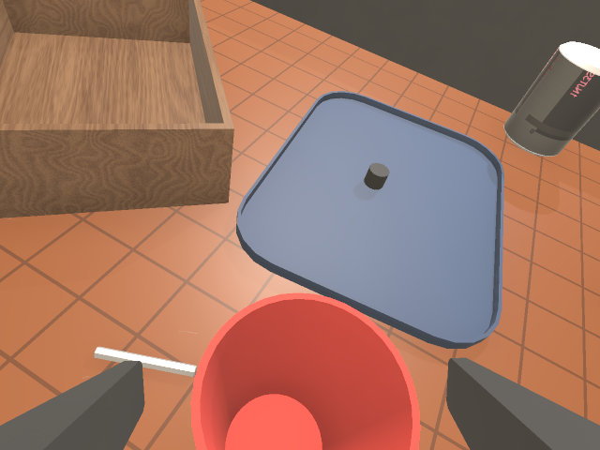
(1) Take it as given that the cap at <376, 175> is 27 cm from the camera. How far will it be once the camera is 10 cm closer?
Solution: That comes to 17 cm.
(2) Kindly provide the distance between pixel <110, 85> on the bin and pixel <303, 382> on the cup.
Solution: Straight line: 26.6 cm.
